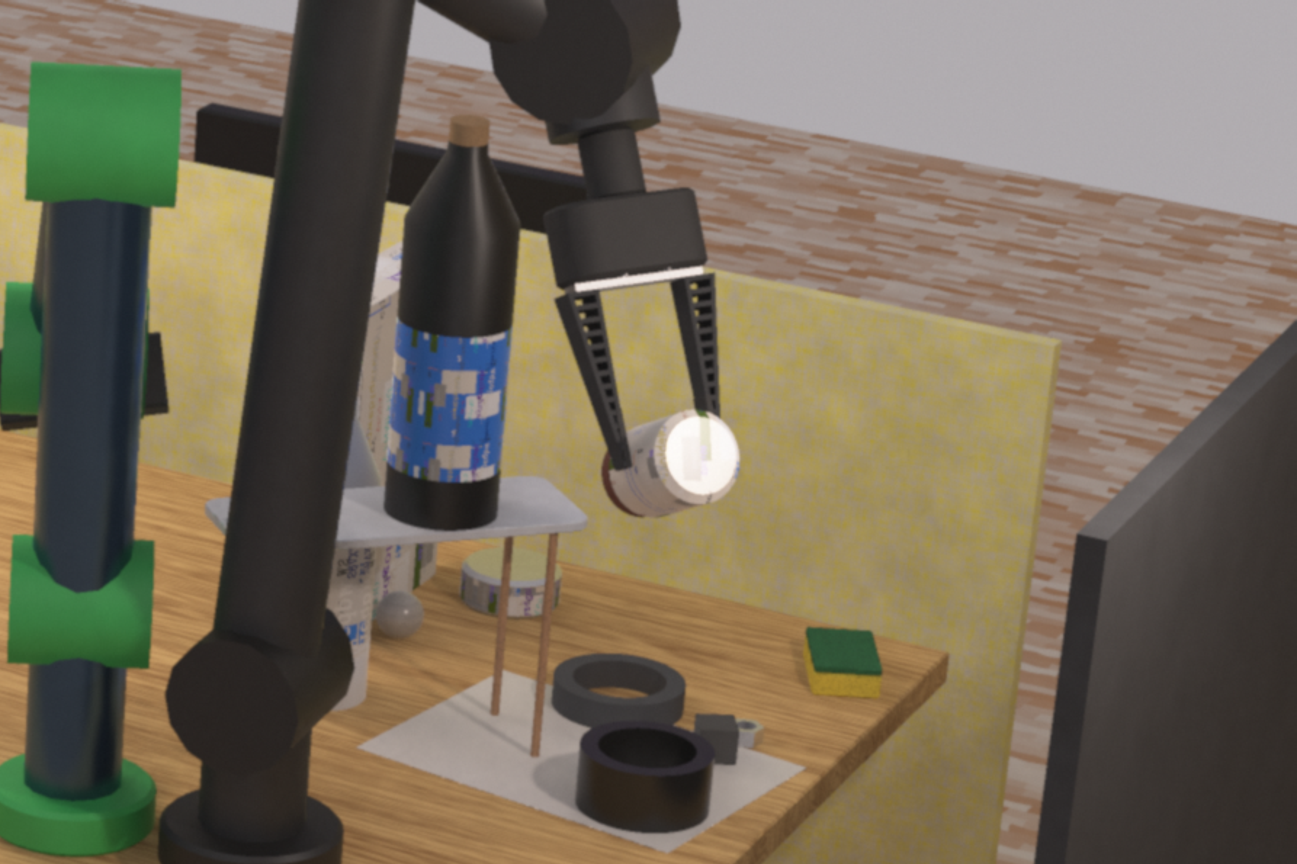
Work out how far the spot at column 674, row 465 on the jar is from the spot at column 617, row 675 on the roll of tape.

65 cm.

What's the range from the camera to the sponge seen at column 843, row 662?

376 cm.

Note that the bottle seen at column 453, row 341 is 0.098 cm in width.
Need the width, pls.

About 9 cm, going by the photo. Is 0.098 cm a typo?

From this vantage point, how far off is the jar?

312 cm.

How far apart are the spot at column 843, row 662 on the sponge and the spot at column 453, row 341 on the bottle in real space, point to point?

52 cm.

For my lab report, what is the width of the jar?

6 cm.

